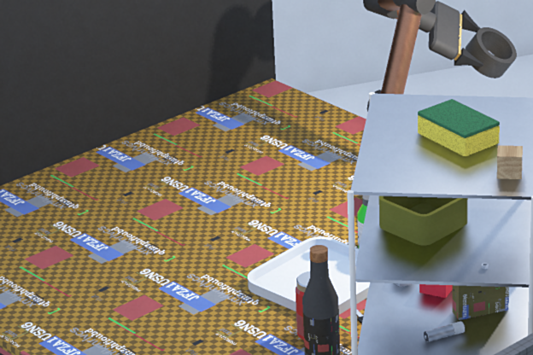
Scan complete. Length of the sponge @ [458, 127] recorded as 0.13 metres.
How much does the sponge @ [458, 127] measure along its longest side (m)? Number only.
0.13

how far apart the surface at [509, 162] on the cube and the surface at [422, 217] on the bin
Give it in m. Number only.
0.2

